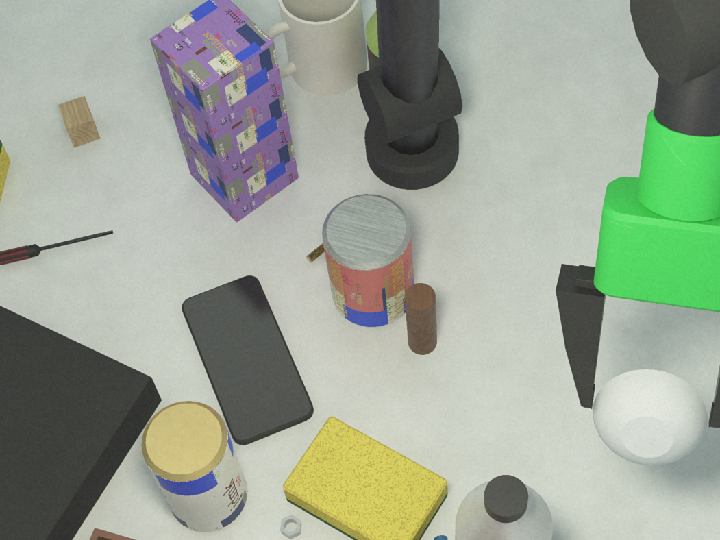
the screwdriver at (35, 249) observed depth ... 1294 mm.
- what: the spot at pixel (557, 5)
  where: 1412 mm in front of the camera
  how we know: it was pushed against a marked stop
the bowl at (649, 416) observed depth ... 955 mm.
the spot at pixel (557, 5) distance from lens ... 1412 mm.
